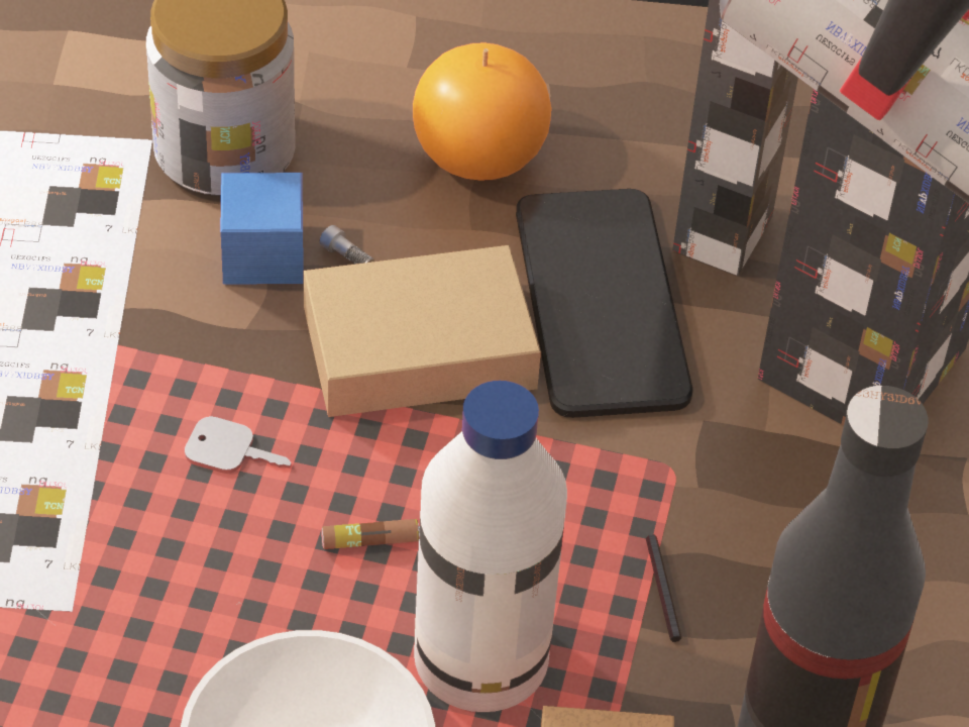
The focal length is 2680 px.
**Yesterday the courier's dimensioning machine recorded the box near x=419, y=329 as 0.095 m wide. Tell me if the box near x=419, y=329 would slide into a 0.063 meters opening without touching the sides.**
No.

